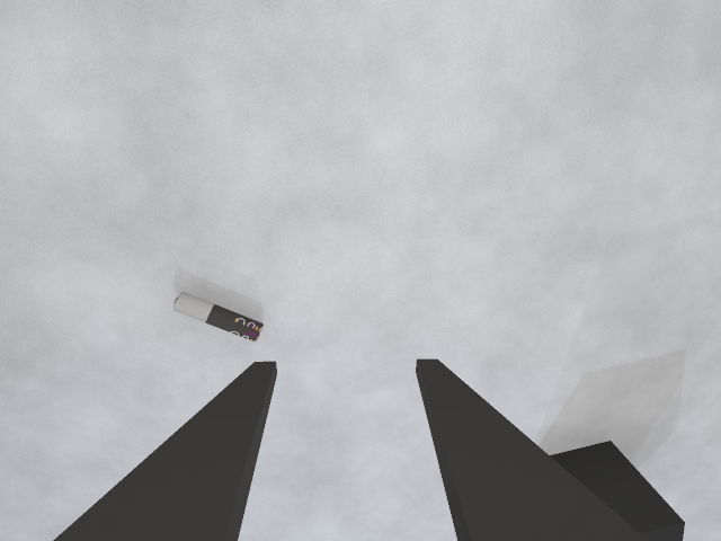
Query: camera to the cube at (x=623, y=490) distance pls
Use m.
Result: It's 0.227 m away.
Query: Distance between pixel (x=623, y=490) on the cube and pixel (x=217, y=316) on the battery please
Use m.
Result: Roughly 0.258 m.
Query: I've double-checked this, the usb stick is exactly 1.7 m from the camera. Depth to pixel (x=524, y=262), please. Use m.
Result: I'd estimate 0.206 m.
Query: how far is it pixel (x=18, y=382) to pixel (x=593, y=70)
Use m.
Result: I'd say 0.334 m.
